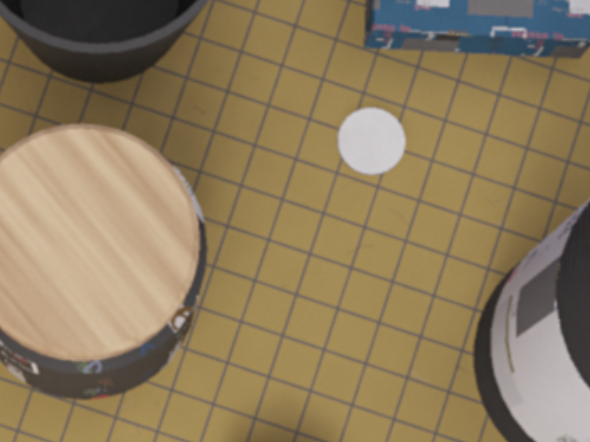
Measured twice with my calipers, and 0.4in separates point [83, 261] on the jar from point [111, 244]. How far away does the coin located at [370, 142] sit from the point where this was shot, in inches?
32.4in from the camera.
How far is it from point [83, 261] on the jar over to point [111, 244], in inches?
Straight line: 0.4in.
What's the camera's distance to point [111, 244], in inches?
The depth is 27.5in.
